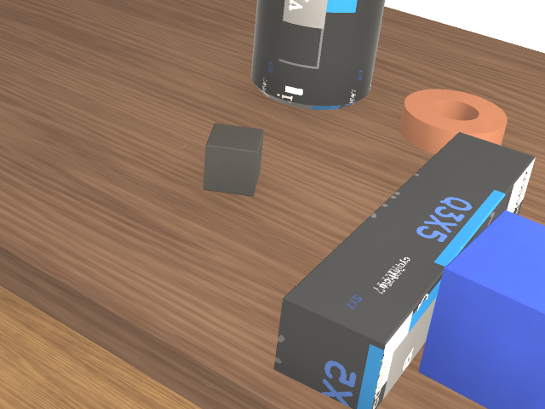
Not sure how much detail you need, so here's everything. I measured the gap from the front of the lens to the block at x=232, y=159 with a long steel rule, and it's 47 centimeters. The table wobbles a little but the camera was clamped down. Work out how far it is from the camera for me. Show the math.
Depth = 47.0 cm (as stated)
There's nothing to calculate: the depth is 47.0 cm.
